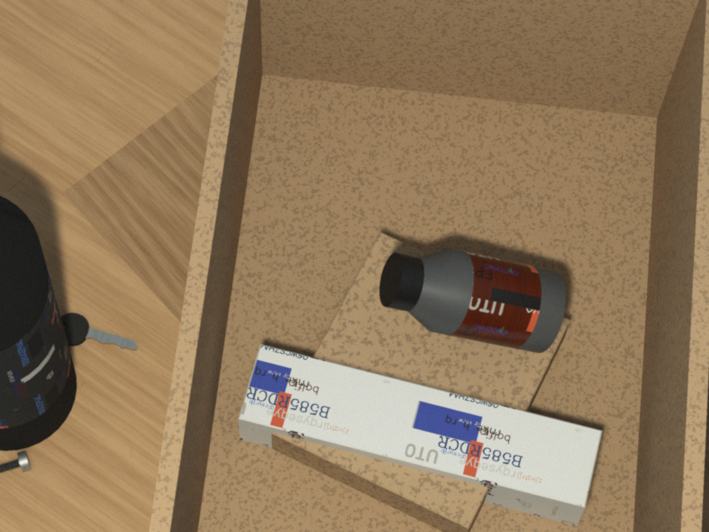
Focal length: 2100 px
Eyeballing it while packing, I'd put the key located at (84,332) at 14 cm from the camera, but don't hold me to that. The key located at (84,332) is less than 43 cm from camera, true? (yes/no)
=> No
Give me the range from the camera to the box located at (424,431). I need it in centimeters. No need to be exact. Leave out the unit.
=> 115
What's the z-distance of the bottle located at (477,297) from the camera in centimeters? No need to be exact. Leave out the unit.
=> 112
